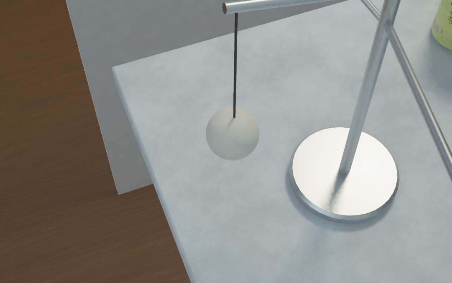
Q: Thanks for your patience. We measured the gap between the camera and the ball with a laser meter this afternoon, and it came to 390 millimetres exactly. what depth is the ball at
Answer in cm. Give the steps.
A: Distance ~ 39.0 cm (given)
So the depth is 39.0 cm.
